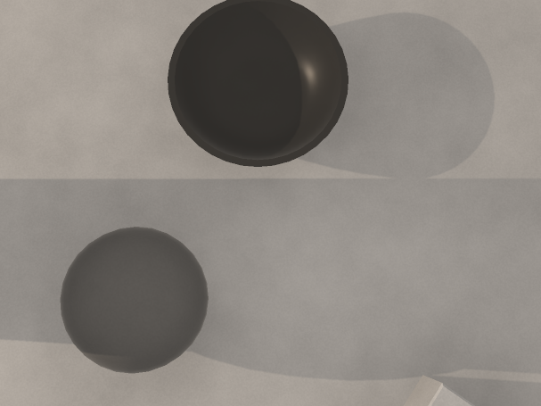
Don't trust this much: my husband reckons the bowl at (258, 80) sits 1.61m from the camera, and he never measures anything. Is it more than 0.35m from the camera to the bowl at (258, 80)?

No

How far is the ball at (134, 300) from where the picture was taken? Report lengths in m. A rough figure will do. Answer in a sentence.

In camera coordinates, the ball at (134, 300) has a depth of 0.22m.

